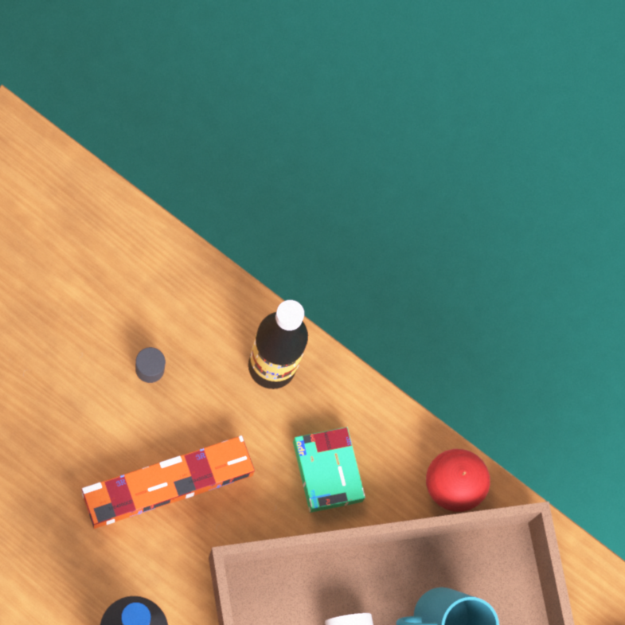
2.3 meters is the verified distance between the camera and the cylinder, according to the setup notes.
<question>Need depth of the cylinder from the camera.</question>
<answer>2.3 meters</answer>
